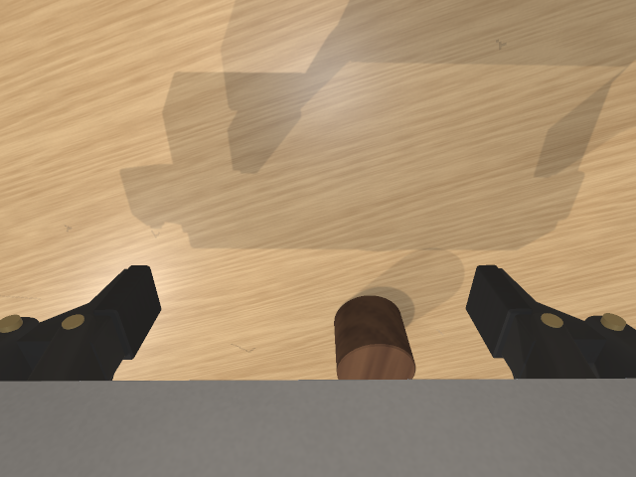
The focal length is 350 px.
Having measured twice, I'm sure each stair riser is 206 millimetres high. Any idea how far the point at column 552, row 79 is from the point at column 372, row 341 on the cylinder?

109 millimetres

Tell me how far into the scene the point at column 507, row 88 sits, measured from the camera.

117 millimetres

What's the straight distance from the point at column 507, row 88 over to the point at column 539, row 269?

81 millimetres

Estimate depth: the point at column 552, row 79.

115 millimetres

